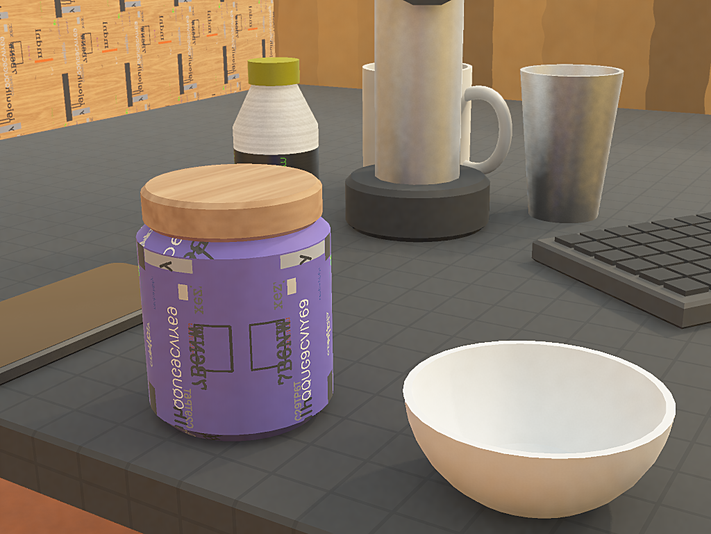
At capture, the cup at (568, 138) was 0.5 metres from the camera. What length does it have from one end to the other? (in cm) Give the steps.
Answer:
Distance = 50.0 cm (given)
Edge pixels: (572, 65), (572, 222)
Size in the image = 222 - 65 = 157 px
Focal length ≈ 960 px
Physical size = distance · size in the image / focal length = 50.0 · 157 / 960 = 8.2 cm
